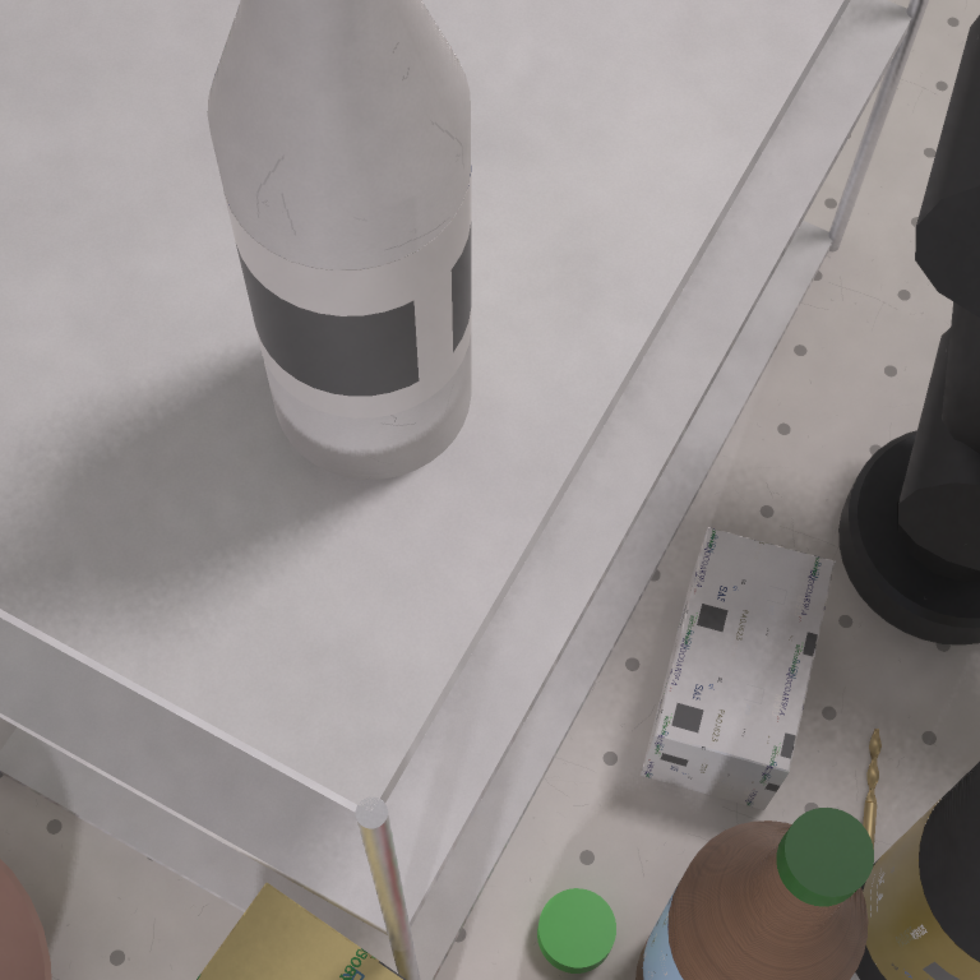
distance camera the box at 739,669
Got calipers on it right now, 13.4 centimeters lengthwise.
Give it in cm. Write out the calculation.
Actual size = 13.4 cm (as stated)
Endpoints: (709, 794), (773, 545)
Apparent size = sqrt((773 - 709)^2 + (794 - 545)^2) = 257 px
Focal length ≈ 1650 px
Depth = focal length * actual size / apparent size = 1650 * 13.4 / 257 = 86.0 cm
